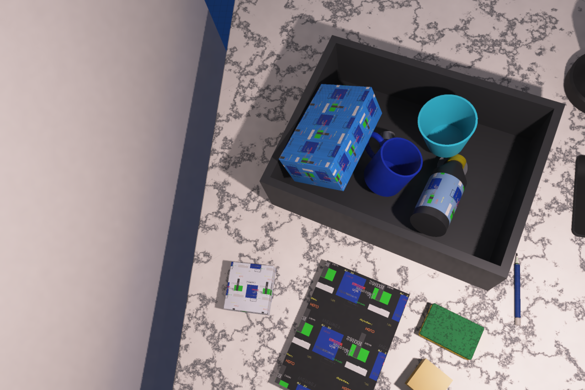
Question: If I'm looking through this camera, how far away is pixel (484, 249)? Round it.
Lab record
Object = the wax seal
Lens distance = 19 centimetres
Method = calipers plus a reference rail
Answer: Approximately 85 centimetres.

